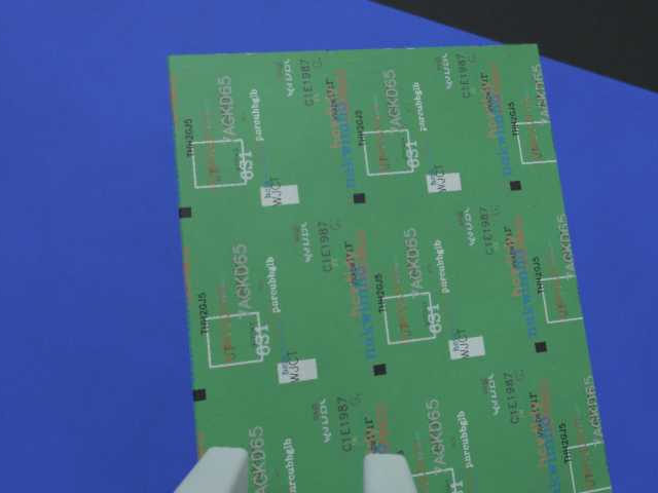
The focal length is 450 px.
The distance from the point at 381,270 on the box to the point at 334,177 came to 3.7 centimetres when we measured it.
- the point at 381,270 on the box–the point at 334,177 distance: 3.7 centimetres
